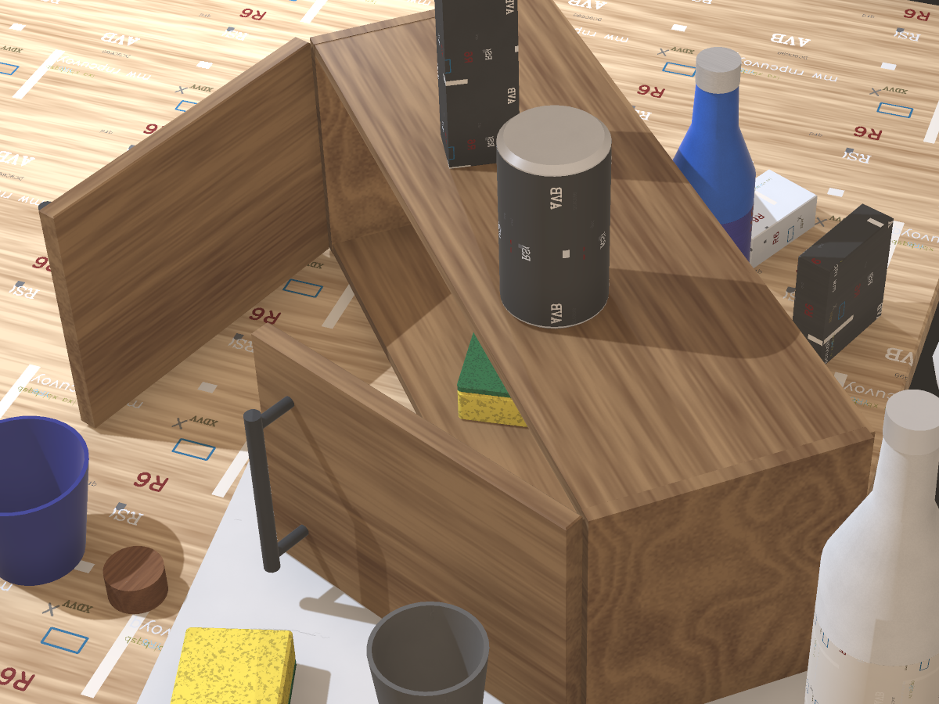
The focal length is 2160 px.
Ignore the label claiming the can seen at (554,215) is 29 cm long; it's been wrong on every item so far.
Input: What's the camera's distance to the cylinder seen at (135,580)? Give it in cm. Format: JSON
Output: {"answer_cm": 138}
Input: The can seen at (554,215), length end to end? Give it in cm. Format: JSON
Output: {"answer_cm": 13}
